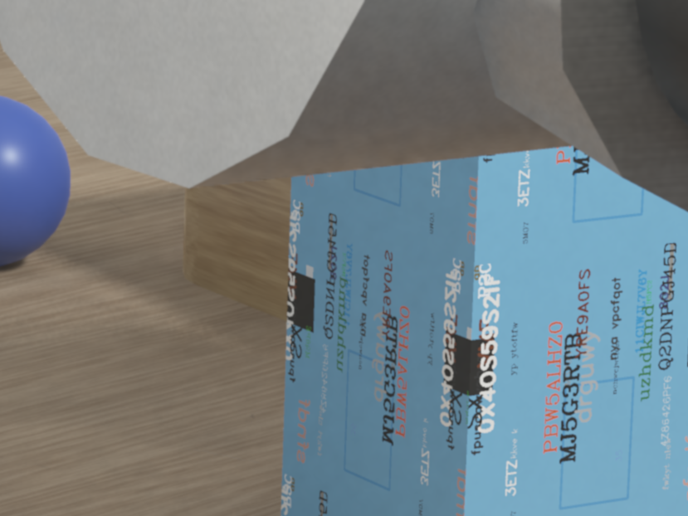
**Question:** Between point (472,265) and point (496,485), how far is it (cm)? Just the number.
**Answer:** 4.2

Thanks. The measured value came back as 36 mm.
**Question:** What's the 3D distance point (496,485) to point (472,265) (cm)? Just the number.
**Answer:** 3.6

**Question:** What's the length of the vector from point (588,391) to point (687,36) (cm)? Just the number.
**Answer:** 27.3

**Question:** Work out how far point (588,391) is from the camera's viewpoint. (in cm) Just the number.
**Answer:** 70.8

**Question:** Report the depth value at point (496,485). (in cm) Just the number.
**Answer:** 70.2

